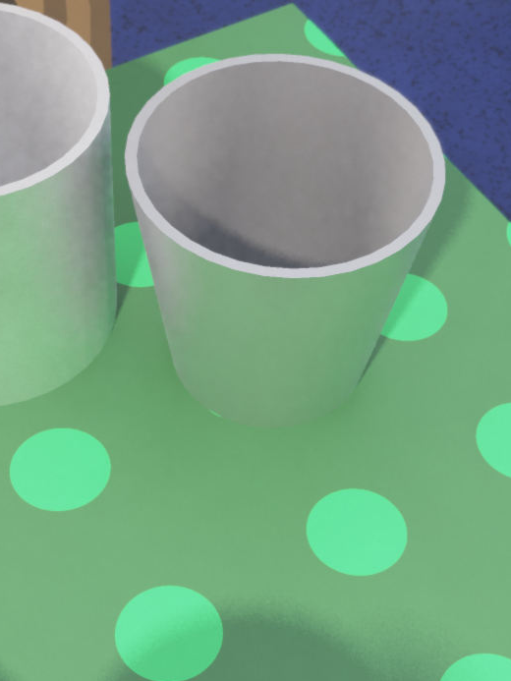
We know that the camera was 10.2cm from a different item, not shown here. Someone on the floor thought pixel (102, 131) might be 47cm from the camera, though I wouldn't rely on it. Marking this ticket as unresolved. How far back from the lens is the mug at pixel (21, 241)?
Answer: 36.4cm.
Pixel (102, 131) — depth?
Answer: 36.9cm.
